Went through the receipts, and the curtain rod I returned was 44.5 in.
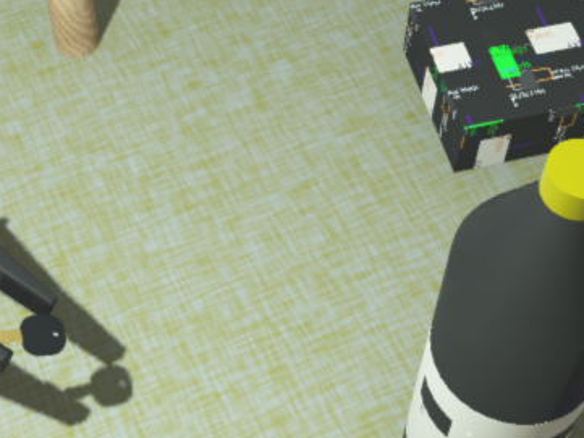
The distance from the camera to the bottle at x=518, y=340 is 21.2 in.
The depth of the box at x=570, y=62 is 34.1 in.
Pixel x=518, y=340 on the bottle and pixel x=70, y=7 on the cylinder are 18.6 in apart.
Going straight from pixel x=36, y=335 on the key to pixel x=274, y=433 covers 7 in.
